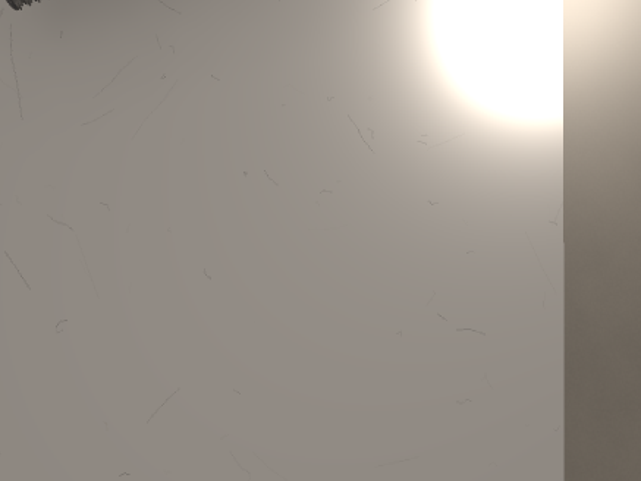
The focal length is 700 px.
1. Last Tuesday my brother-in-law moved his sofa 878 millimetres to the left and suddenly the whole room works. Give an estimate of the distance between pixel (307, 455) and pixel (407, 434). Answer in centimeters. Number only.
2.8
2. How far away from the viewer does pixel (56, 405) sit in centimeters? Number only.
19.1
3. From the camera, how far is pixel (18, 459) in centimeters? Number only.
18.9
